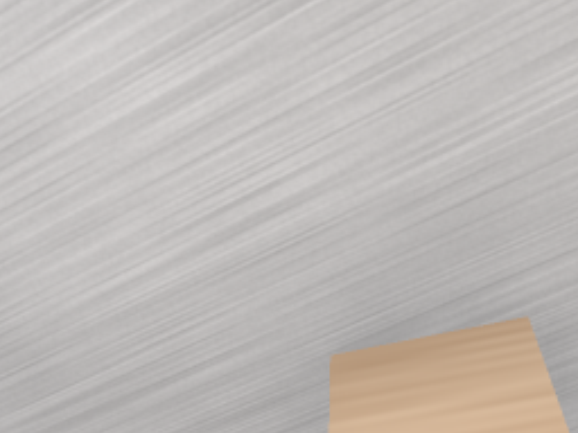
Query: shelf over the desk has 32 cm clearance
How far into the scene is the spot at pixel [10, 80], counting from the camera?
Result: about 9.5 cm
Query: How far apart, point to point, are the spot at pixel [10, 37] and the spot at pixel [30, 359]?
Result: about 5.5 cm
